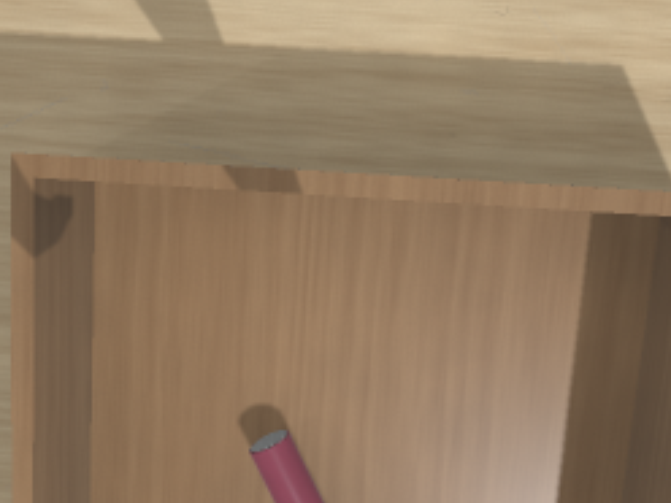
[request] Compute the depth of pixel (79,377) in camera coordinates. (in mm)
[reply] 231
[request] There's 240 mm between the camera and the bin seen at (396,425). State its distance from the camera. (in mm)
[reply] 240
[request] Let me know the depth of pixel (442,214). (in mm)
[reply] 233
